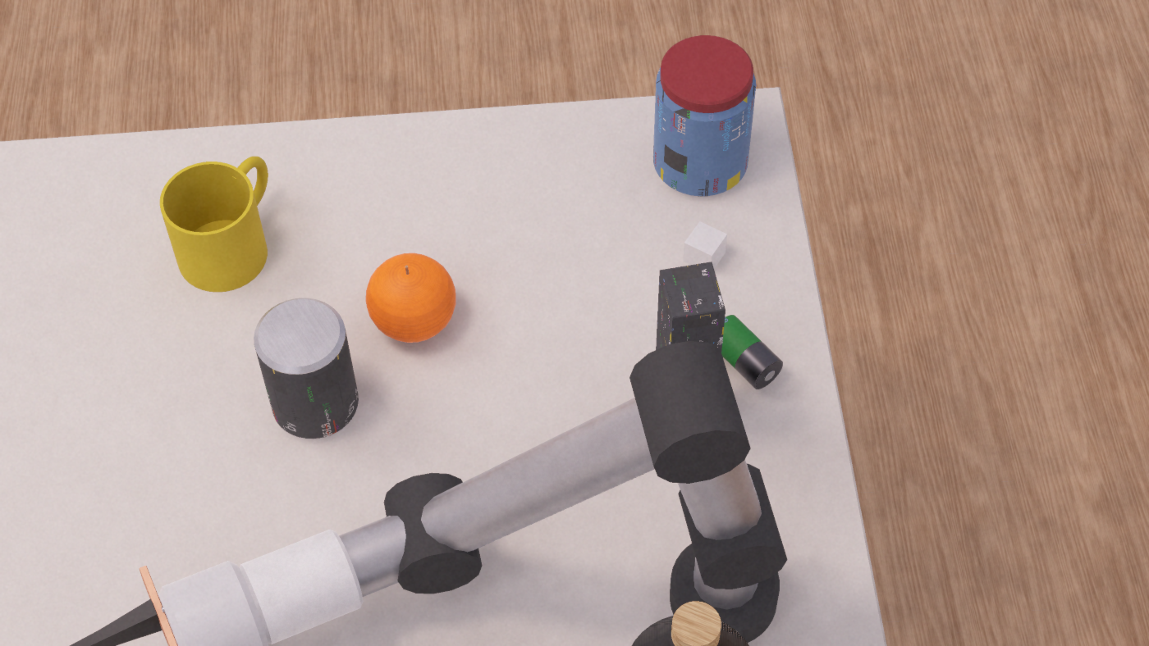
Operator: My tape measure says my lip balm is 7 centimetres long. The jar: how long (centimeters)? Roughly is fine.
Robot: 15 centimetres
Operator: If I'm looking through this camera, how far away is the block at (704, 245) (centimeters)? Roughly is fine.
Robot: 167 centimetres
